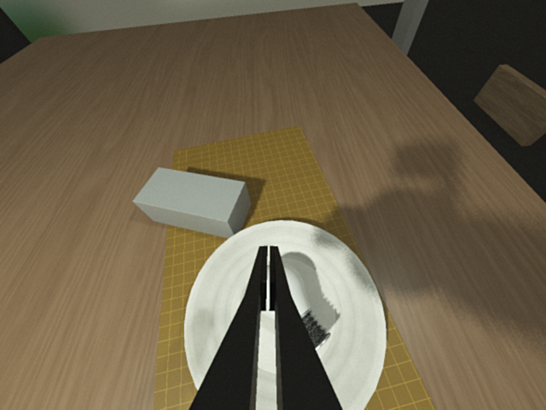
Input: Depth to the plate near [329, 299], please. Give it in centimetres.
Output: 21.8 centimetres
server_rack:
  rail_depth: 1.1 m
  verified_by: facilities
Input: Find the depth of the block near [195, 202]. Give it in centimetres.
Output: 24.5 centimetres
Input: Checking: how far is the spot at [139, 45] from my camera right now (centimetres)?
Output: 67.6 centimetres
